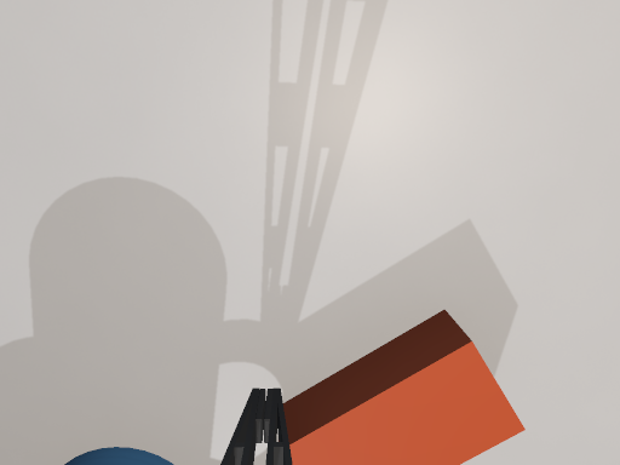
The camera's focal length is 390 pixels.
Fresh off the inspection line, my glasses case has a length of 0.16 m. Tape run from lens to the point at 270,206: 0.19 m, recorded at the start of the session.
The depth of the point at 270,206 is 0.19 m.
